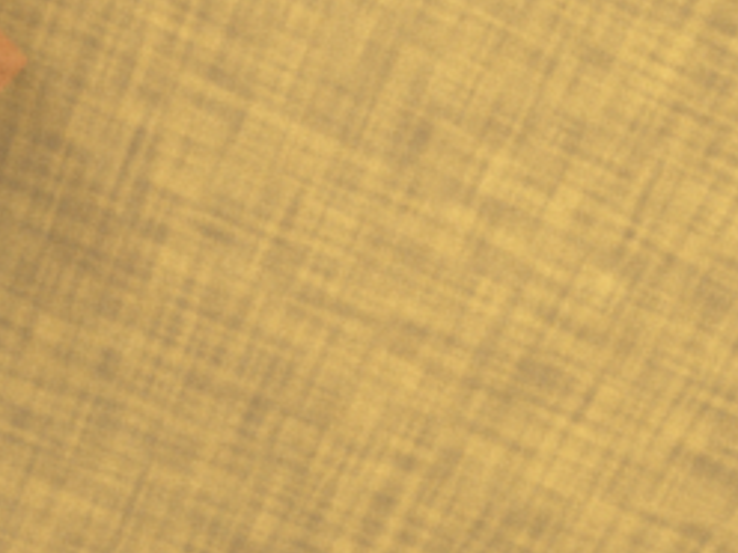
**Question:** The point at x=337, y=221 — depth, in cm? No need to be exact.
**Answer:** 16cm

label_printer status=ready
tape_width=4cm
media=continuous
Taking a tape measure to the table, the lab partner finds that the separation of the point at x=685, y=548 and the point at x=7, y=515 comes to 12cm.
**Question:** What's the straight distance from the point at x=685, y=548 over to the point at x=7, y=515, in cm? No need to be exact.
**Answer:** 12cm

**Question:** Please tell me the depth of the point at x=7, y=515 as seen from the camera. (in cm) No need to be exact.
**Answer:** 16cm

